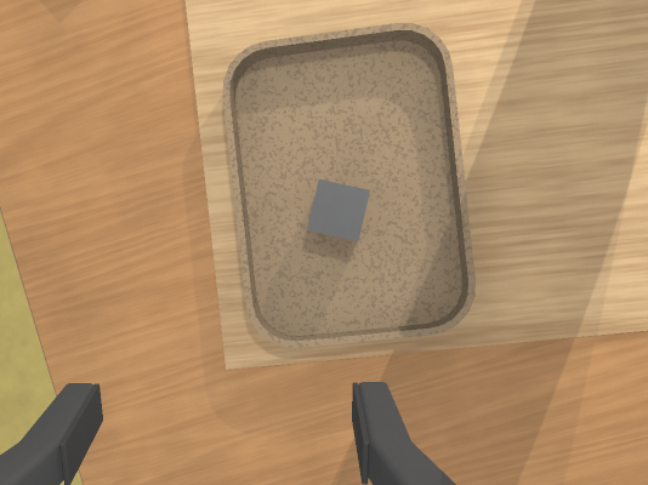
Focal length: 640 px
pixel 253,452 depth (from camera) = 17.5 inches
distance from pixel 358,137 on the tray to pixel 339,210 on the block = 2.4 inches
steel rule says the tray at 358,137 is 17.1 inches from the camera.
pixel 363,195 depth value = 15.8 inches
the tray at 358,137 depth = 17.1 inches
